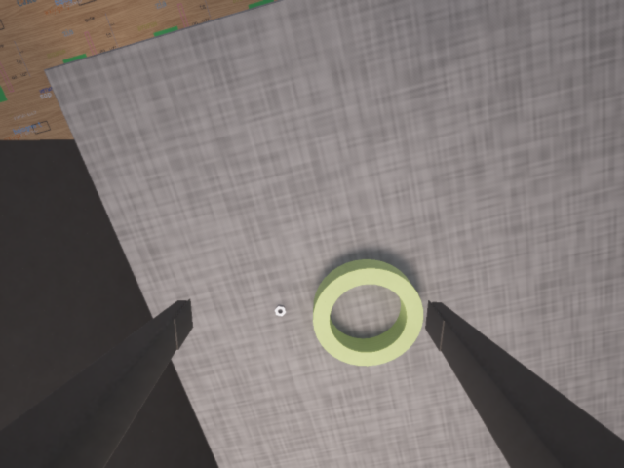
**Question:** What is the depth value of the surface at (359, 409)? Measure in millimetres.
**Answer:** 382 millimeters.

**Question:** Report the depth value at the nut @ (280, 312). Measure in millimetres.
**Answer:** 344 millimeters.

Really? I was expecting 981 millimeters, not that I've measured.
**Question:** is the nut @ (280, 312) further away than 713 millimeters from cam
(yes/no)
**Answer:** No.

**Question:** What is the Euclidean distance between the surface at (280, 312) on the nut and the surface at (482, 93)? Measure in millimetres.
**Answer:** 280 millimeters.

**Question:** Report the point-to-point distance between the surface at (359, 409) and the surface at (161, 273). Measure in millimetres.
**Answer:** 270 millimeters.

